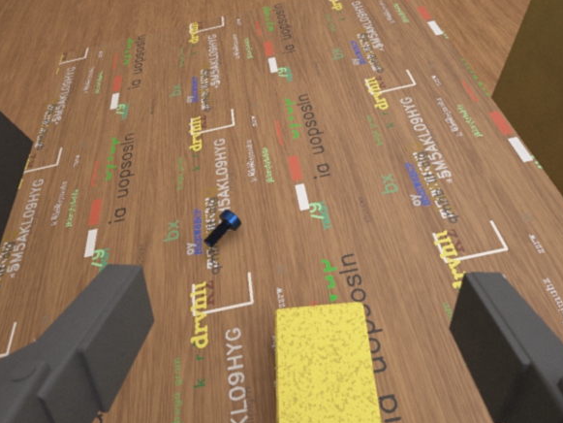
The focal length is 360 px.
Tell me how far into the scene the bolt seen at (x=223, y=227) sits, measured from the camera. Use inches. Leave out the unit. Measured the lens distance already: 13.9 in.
13.9

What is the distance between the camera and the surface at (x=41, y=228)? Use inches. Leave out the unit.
16.2

